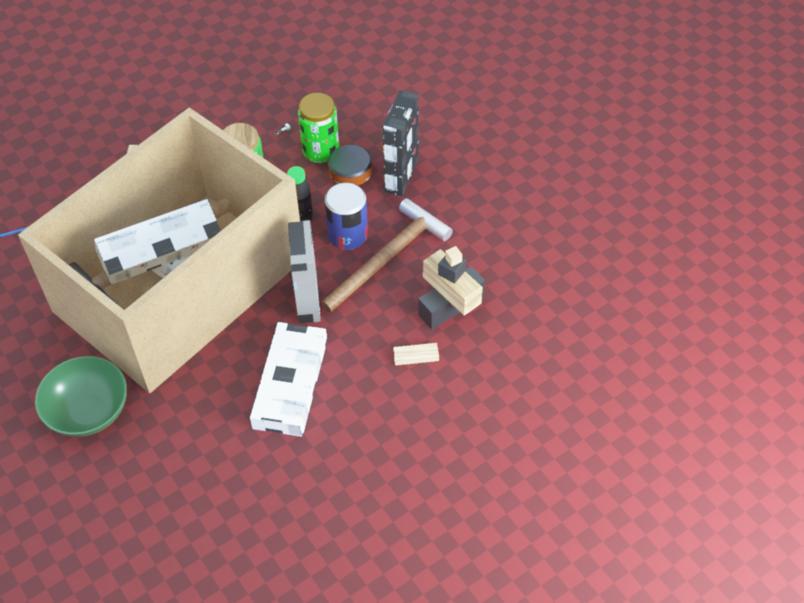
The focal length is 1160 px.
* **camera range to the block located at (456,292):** 1.97m
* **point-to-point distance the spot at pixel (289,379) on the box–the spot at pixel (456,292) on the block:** 0.32m
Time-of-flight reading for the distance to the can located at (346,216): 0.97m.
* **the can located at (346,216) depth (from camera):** 0.97m
